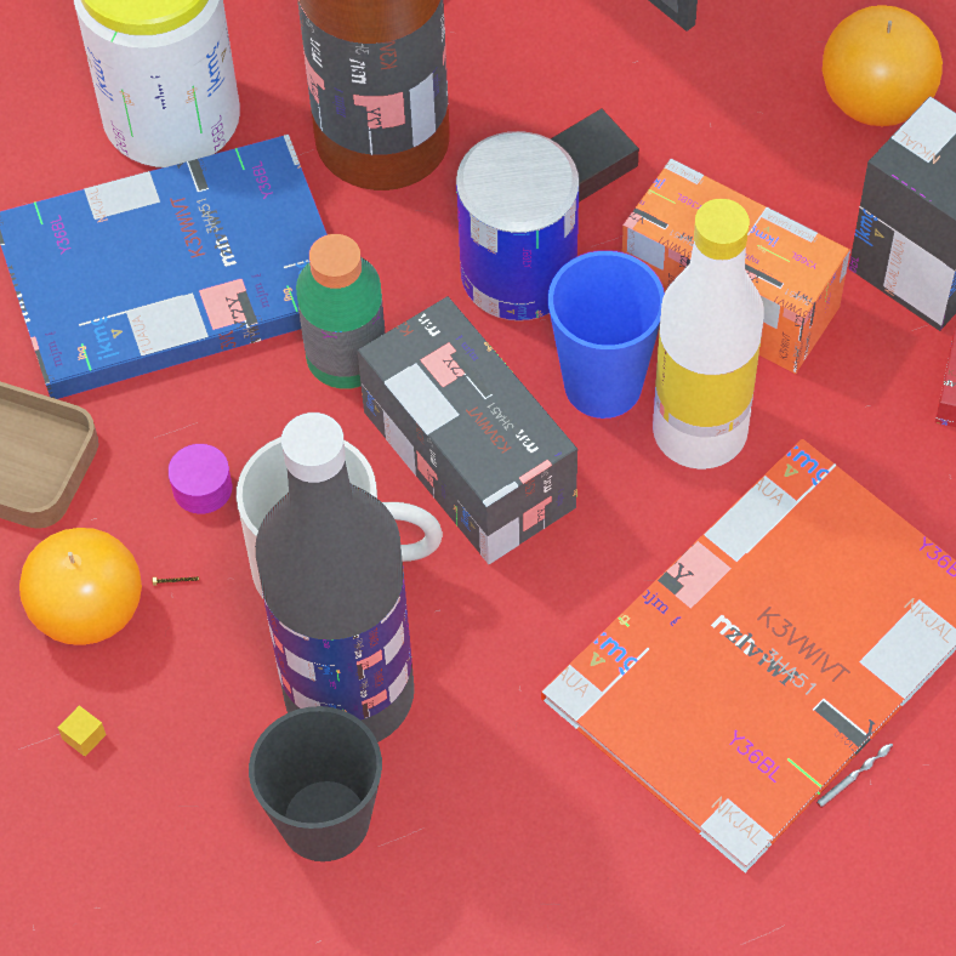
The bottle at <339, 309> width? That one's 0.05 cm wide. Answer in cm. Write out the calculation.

0.05 cm can't be right, so I'll go by the picture.
Distance from the camera ≈ 163.8 cm
Edges: (300, 316), (382, 306)
Span in pixels = sqrt((382 - 300)^2 + (316 - 306)^2) = 83 px
Focal length ≈ 2730 px
Physical span = distance from the camera * span in pixels / focal length = 163.8 * 83 / 2730 = 5.0 cm
